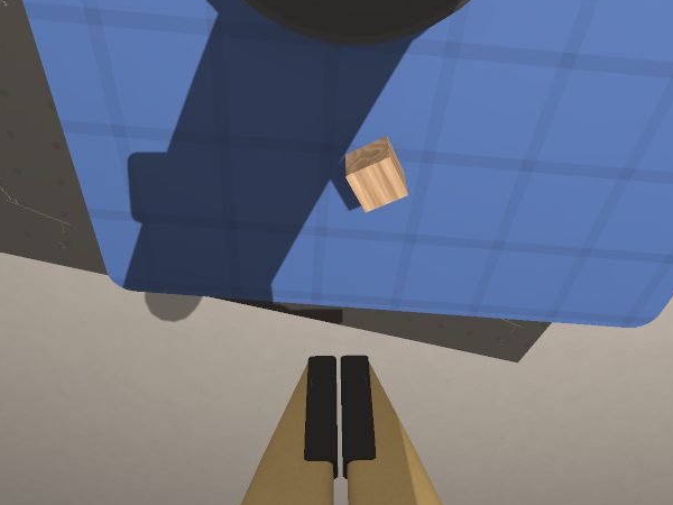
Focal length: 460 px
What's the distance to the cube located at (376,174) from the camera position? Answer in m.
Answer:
0.221
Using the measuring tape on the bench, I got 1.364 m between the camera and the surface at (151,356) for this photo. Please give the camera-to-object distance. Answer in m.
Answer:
1.364
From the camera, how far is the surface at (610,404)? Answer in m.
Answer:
1.453
